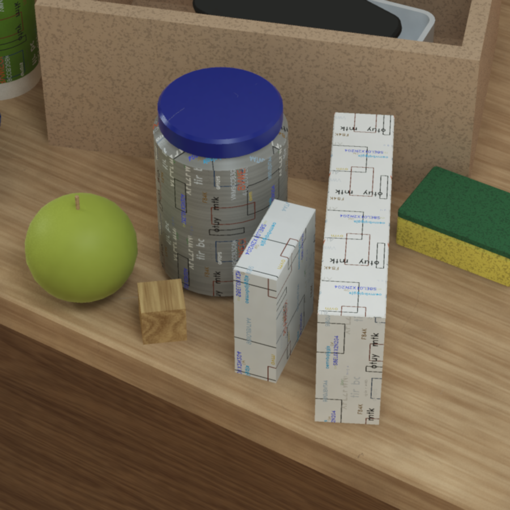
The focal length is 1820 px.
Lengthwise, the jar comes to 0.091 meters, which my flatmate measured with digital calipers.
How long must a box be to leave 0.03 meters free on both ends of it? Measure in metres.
0.151
